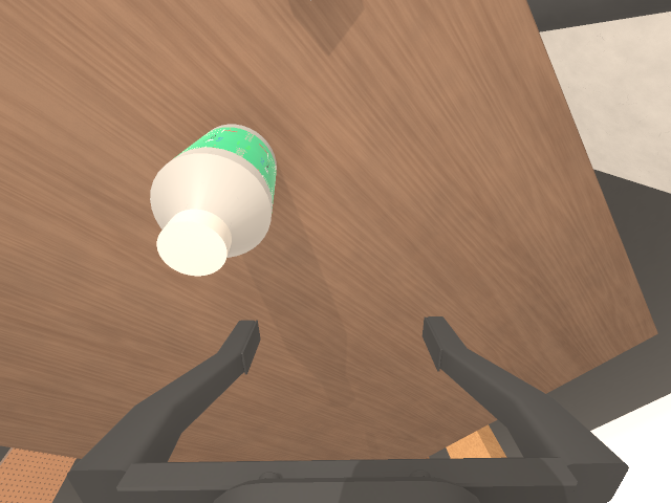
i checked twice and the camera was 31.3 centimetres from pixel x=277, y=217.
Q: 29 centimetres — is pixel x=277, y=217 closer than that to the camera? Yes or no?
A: no
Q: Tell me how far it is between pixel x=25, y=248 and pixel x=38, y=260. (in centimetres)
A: 1.6 centimetres
